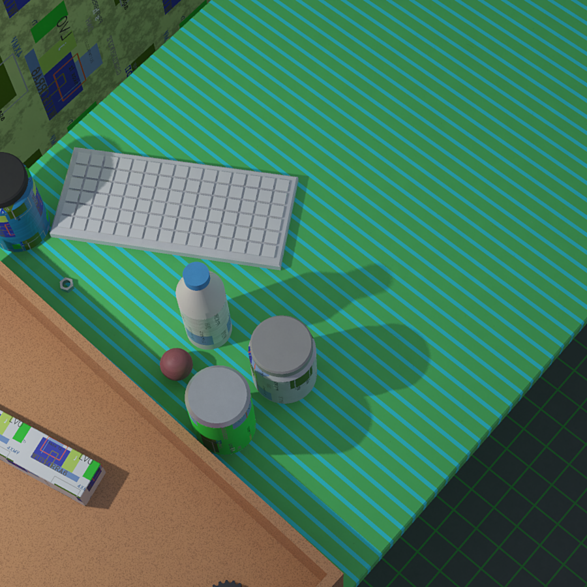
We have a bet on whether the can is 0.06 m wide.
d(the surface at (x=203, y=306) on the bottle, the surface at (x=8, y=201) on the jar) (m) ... 0.28
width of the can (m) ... 0.07
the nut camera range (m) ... 1.59
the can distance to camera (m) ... 1.39
